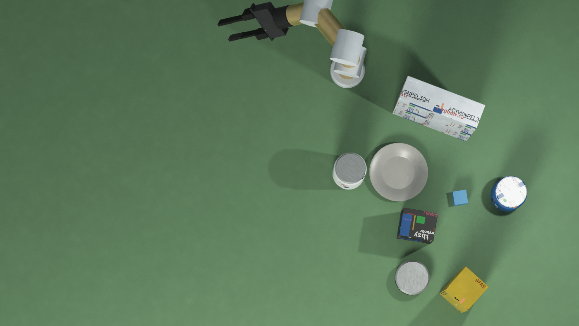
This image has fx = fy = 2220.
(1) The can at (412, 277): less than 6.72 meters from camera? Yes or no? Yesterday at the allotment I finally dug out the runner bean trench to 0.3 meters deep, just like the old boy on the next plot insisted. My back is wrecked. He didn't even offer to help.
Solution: yes
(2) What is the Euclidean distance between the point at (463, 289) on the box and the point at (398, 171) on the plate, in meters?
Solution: 0.38 meters
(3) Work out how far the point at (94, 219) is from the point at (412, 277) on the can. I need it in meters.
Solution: 0.8 meters
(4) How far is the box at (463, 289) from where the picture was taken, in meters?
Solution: 5.29 meters
